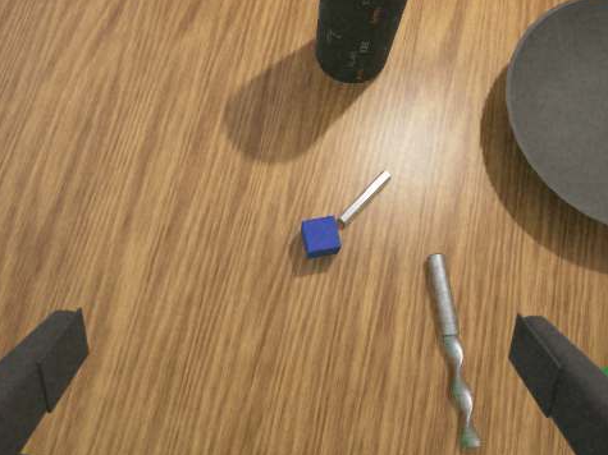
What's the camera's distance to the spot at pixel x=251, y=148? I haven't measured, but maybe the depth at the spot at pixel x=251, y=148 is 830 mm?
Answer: 350 mm.
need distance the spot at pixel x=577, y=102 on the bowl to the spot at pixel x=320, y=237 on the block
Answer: 215 mm.
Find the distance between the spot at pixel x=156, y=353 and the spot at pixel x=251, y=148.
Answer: 148 mm.
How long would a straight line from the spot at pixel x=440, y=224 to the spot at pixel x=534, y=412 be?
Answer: 130 mm.
